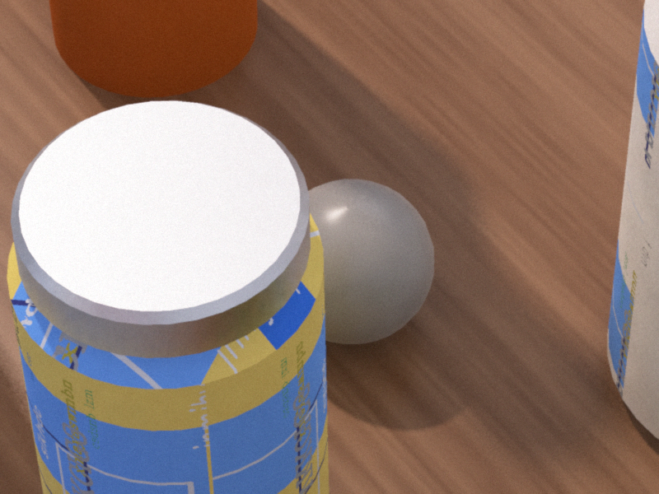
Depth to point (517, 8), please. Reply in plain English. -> The distance between the lens and point (517, 8) is 752 mm.
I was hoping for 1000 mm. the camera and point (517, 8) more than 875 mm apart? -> No.
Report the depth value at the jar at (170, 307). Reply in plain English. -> Seen from the camera, the jar at (170, 307) lies at a depth of 522 mm.
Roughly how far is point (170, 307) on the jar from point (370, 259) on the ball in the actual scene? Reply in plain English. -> Point (170, 307) on the jar and point (370, 259) on the ball are 125 mm apart.
